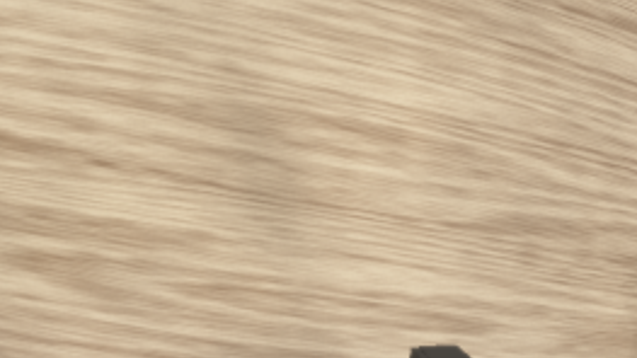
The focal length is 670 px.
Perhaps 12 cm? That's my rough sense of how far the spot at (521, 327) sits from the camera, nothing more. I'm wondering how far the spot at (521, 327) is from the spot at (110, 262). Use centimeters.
Somewhere around 9.9 centimetres.

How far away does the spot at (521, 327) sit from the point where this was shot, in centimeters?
Its depth is about 15.9 centimetres.

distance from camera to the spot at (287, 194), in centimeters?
14.4 centimetres.

